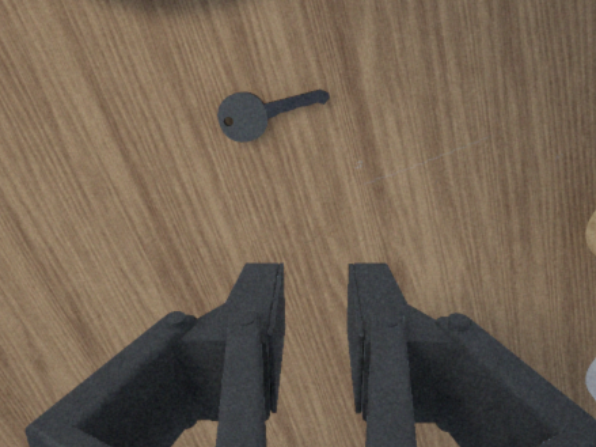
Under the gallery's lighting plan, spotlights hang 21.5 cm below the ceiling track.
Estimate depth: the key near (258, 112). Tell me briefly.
17 cm.

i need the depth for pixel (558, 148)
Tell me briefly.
17.7 cm or so.

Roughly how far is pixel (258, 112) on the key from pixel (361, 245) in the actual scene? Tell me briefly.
Around 7.7 cm, point to point.

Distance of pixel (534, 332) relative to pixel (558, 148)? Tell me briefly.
Just about 9.6 cm.

